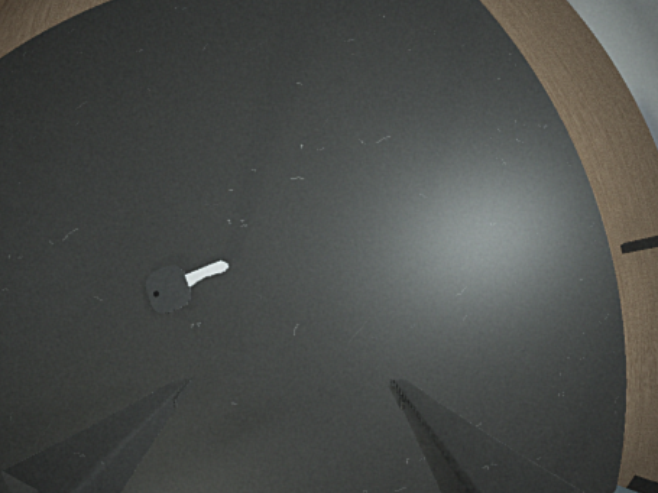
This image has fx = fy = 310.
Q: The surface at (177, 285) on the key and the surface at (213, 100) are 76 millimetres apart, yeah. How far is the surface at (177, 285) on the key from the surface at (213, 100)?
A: 76 millimetres
